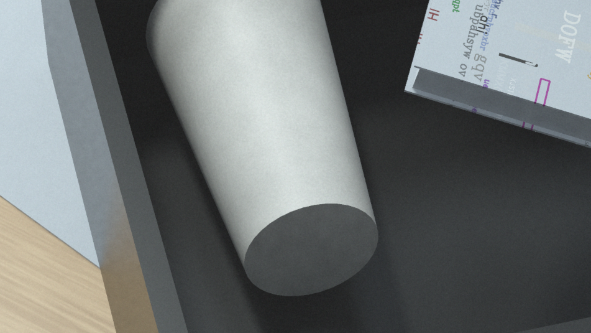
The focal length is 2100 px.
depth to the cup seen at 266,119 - 0.702 meters.
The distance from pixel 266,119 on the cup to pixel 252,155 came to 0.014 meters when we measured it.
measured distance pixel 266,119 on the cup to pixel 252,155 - 0.014 meters.
